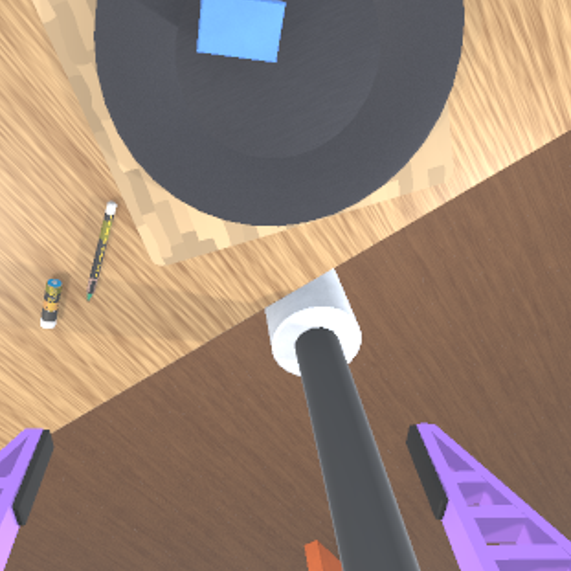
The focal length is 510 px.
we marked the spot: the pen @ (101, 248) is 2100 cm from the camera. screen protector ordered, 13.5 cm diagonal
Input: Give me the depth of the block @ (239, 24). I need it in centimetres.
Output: It's 31.1 cm away.
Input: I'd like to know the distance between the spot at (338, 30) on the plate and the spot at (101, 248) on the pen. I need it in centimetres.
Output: Roughly 26.5 cm in a straight line.
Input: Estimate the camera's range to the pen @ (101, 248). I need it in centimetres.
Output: About 43.7 cm, going by the photo. Is 2100 cm a typo?
